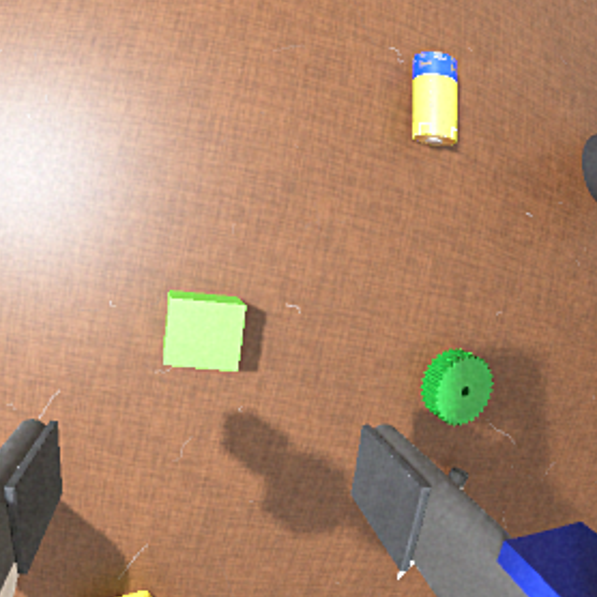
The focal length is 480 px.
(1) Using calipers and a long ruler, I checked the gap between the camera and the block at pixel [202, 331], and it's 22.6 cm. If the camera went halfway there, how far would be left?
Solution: 11.3 cm.
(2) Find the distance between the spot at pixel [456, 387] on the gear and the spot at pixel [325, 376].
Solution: ~8.2 cm.
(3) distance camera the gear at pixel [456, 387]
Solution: ~28.4 cm.
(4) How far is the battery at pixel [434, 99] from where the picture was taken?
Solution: ~25.1 cm.
